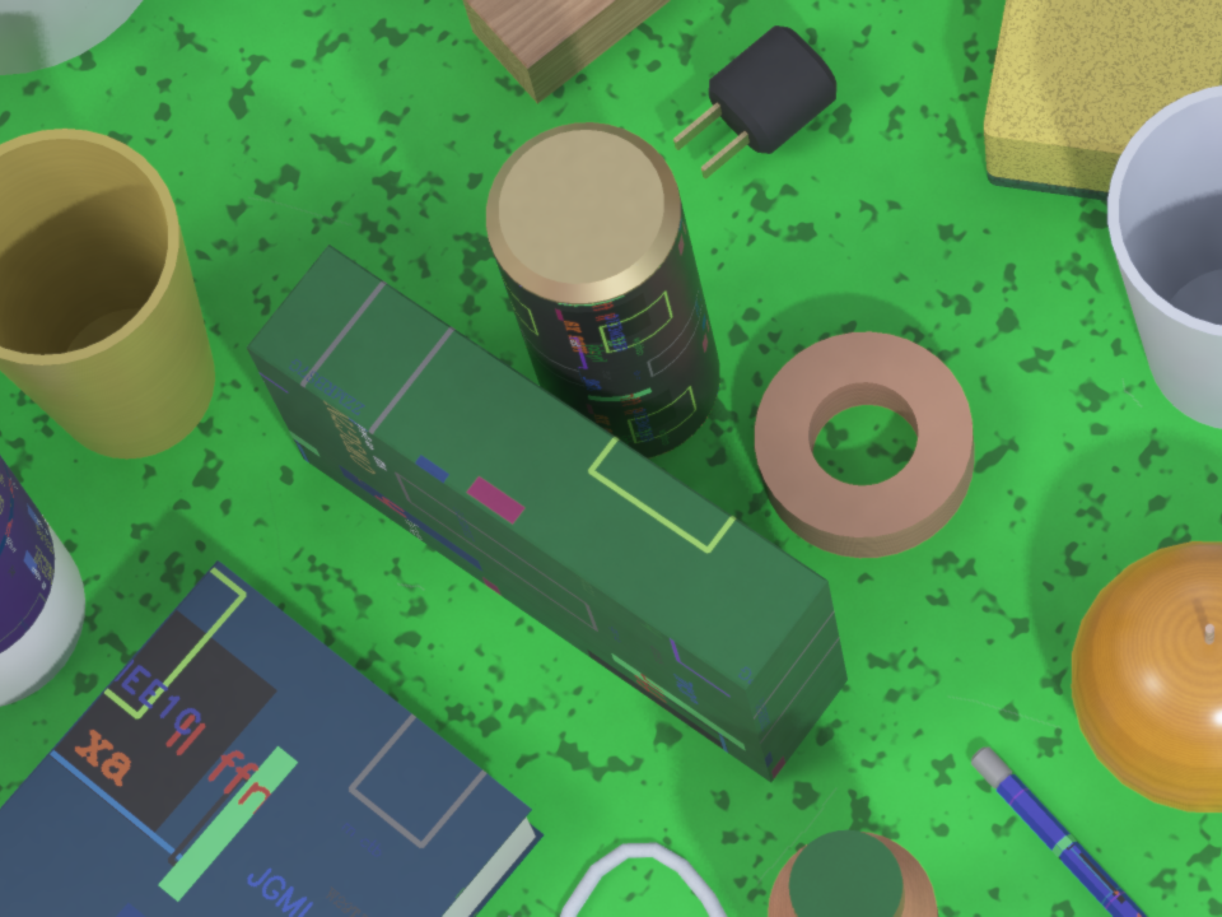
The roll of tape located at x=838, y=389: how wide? Approx. 2.5 inches.
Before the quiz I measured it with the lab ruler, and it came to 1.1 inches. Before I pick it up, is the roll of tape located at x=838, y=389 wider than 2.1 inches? No.
